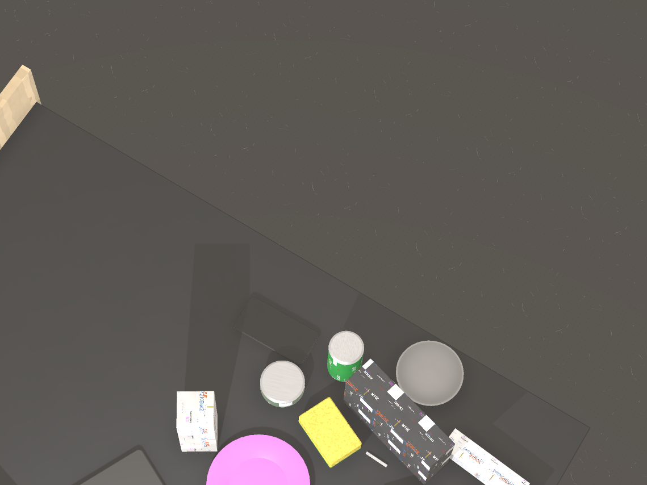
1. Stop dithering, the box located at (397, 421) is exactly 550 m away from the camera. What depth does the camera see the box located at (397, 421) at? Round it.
It looks closer to 3.1 m, so I'd double-check that 550 m.
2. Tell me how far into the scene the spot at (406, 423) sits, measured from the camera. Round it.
about 3.1 m
